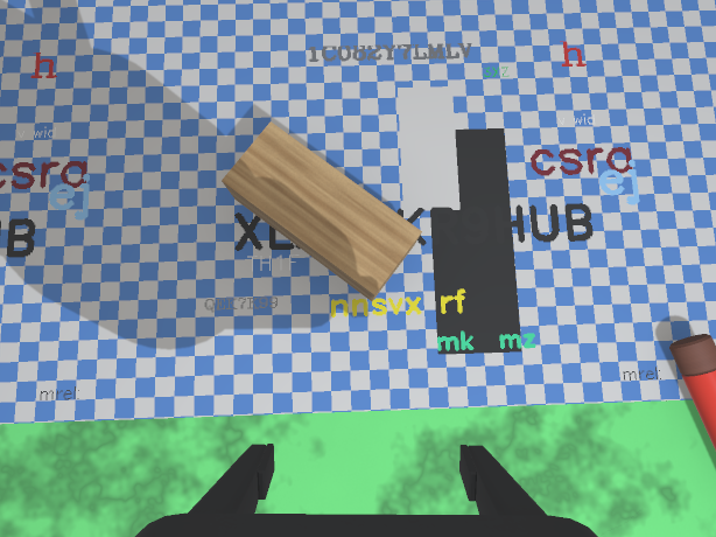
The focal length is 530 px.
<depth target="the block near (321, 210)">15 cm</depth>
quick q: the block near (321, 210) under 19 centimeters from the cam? yes
